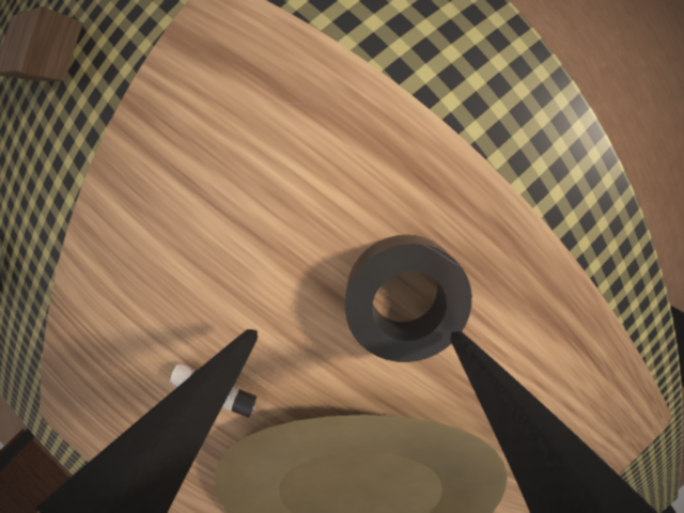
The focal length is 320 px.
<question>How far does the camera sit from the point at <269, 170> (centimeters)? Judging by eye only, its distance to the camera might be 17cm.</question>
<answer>14cm</answer>
